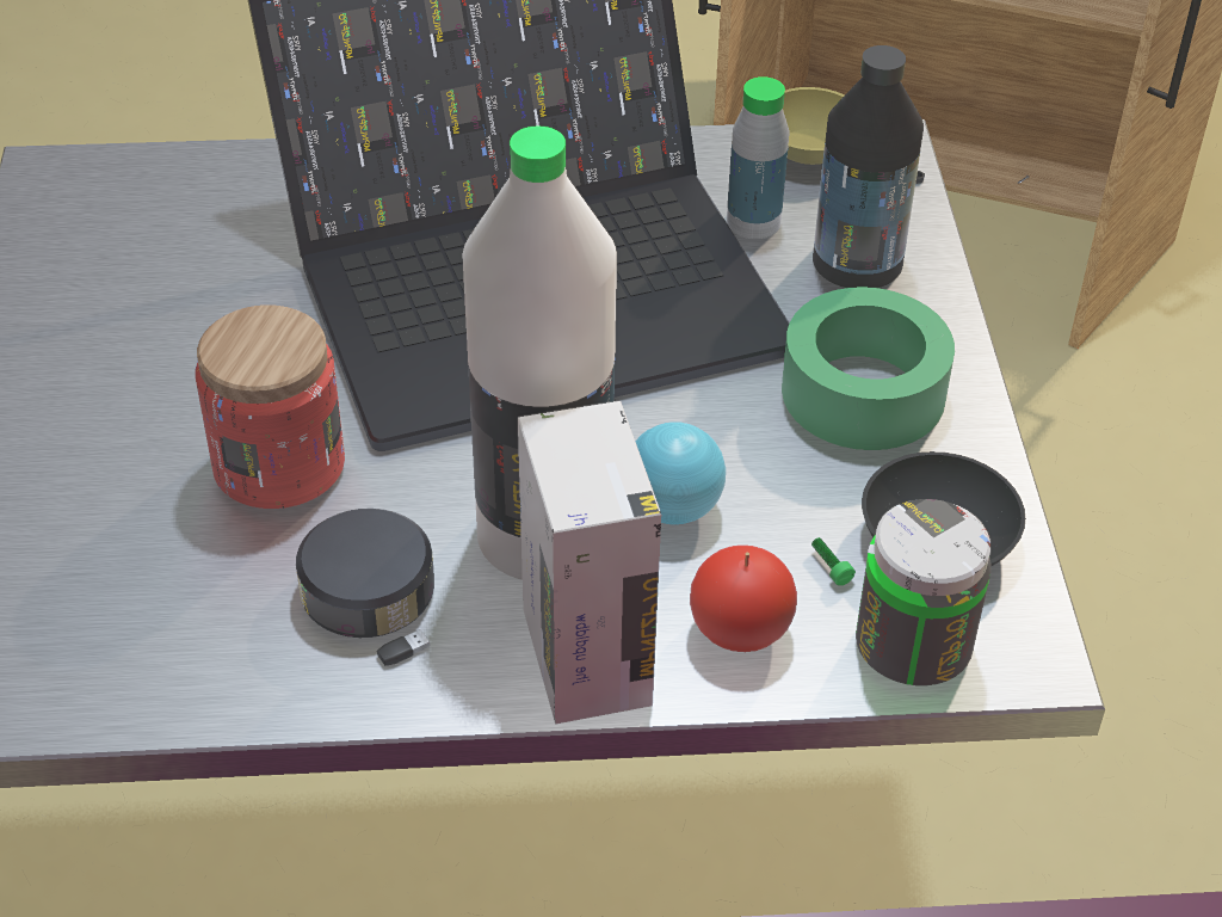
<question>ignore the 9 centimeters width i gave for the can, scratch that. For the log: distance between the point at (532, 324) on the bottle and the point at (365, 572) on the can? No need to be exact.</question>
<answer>about 21 centimeters</answer>
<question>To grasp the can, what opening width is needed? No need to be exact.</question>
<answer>about 8 centimeters</answer>
